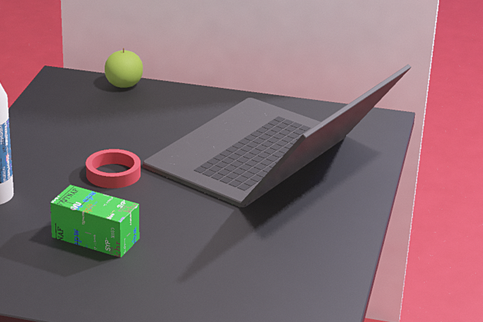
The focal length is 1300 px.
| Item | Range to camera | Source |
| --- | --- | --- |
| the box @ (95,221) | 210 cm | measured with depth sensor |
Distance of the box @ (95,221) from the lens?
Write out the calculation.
Depth ≈ 210.0 cm (from the question)
No estimate is needed, so the answer is 210.0 cm.
